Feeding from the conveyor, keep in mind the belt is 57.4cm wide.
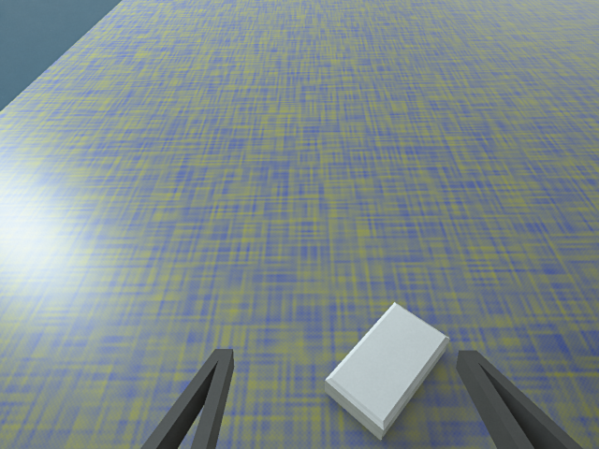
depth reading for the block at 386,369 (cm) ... 11.1
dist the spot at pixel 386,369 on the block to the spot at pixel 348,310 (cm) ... 2.9
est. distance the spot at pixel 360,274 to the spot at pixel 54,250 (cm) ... 12.3
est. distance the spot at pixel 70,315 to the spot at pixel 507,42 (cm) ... 32.8
